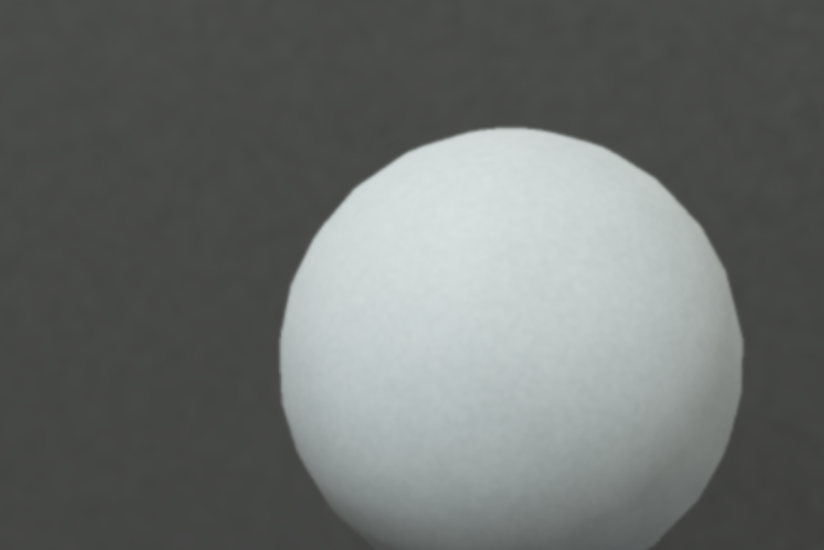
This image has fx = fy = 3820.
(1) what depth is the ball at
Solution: Depth: 13.1 inches.
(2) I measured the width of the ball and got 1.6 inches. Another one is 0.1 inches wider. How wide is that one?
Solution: Going by the figure you gave, it's 1.7 inches.
